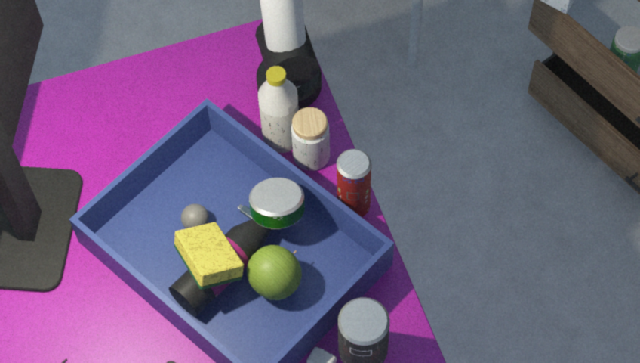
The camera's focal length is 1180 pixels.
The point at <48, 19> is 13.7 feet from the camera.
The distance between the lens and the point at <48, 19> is 13.7 feet.
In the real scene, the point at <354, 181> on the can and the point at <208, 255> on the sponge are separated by 1 foot, point to point.
